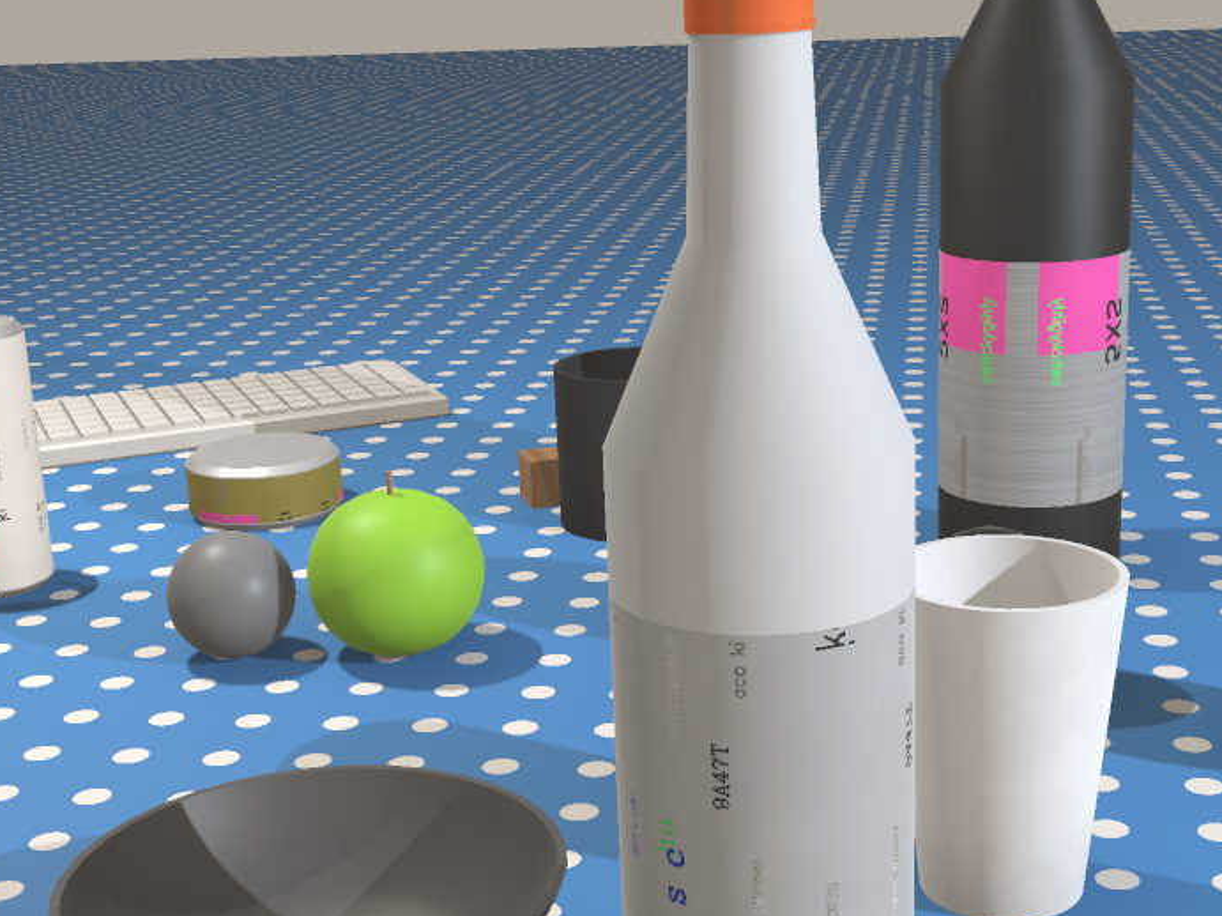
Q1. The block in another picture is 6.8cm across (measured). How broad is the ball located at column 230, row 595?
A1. The ball located at column 230, row 595: about 5.5cm.

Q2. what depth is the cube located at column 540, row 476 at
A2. Approximately 107.4cm.

